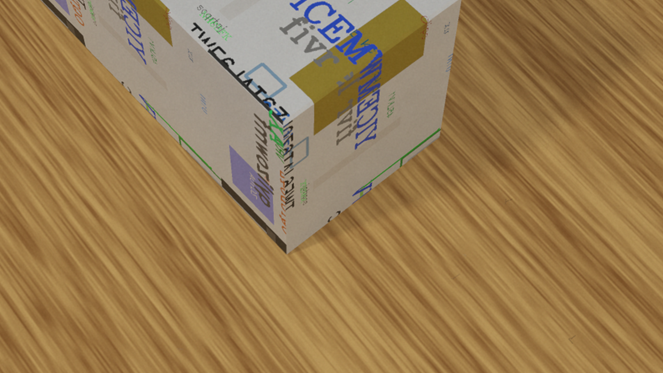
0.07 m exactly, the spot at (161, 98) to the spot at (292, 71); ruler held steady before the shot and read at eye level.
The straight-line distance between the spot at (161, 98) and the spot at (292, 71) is 0.07 m.
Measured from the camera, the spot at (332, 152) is 0.36 m away.
